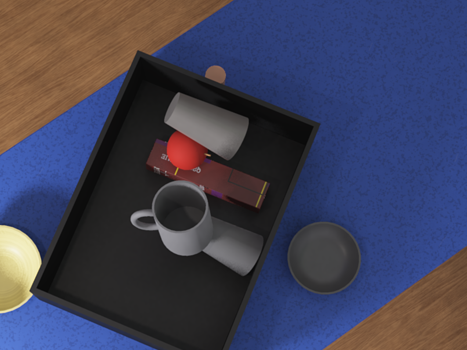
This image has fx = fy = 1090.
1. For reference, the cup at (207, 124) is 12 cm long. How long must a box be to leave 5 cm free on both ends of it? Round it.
22 cm
